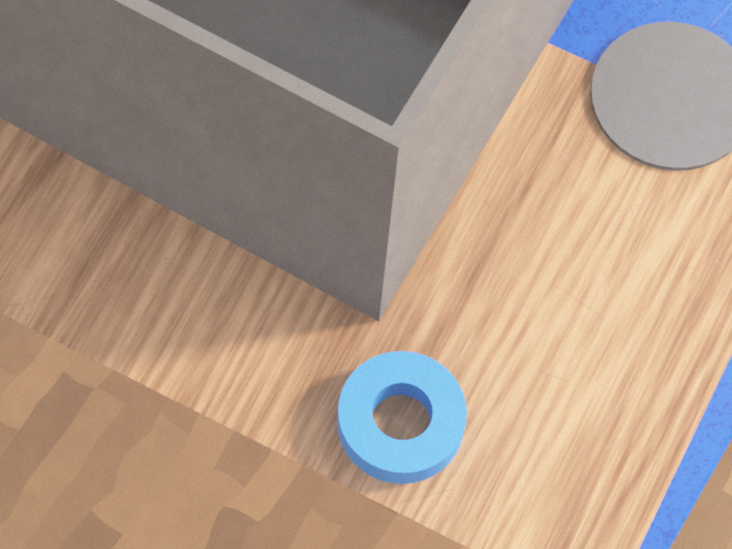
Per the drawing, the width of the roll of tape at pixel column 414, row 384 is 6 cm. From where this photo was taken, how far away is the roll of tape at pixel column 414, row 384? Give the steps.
True size = 6.0 cm (given)
Edge pixels: (338, 401), (463, 433)
Apparent size = sqrt((463 - 338)^2 + (433 - 401)^2) = 129 px
Focal length ≈ 2420 px
Depth = focal length * true size / apparent size = 2420 * 6.0 / 129 = 112.6 cm
